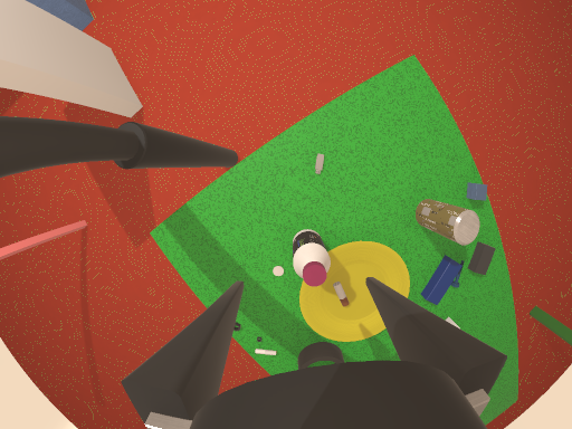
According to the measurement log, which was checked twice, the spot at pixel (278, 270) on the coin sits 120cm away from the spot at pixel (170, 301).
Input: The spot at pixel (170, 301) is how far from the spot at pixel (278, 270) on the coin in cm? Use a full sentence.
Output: Measured in 3D, the distance from the spot at pixel (278, 270) on the coin to the spot at pixel (170, 301) is 120cm.
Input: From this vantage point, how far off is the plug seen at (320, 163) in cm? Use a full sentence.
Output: Measured from the camera, the plug seen at (320, 163) is 40.3cm away.
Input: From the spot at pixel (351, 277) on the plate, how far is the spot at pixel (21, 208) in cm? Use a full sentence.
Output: The Euclidean distance from the spot at pixel (351, 277) on the plate to the spot at pixel (21, 208) measures 237.6cm.
